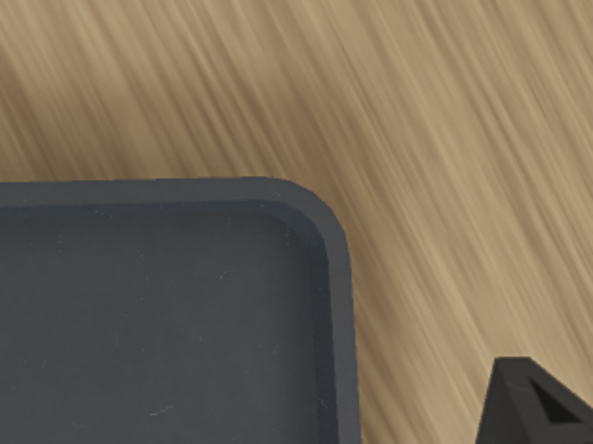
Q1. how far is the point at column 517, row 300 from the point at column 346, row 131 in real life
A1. 79 millimeters.

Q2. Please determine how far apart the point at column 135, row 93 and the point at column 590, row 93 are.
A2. 153 millimeters.

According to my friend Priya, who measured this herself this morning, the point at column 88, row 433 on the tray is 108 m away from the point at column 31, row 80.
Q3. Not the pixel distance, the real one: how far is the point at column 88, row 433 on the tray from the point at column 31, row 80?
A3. Roughly 108 millimeters. The 108 m figure must have the wrong number or unit.

